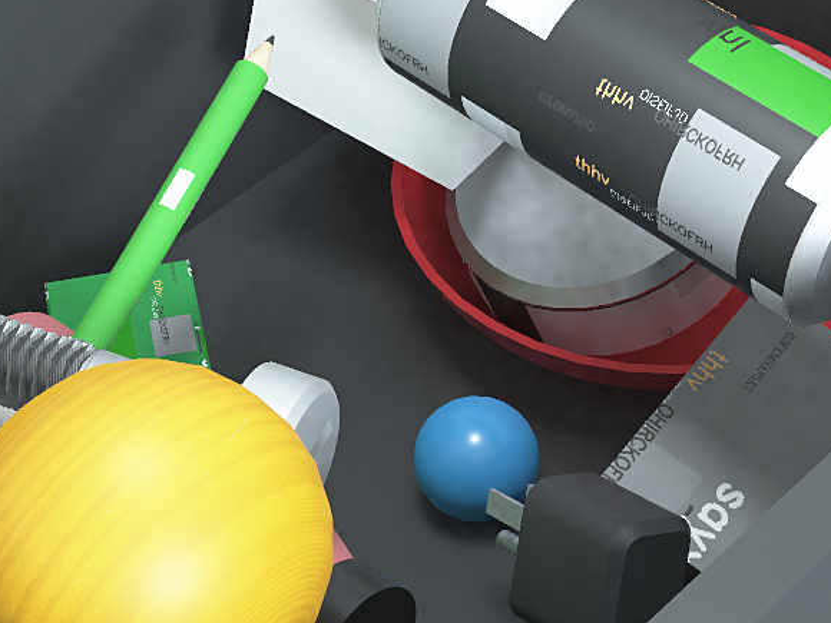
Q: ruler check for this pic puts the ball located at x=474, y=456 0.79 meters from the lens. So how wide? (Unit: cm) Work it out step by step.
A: Depth = 79.0 cm (your figure)
Endpoints: (422, 491), (528, 425)
Apparent size = sqrt((528 - 422)**2 + (491 - 425)**2) = 125 px
Focal length ~ 2290 px
True size = depth * apparent size / focal length = 79.0 * 125 / 2290 = 4.3 cm
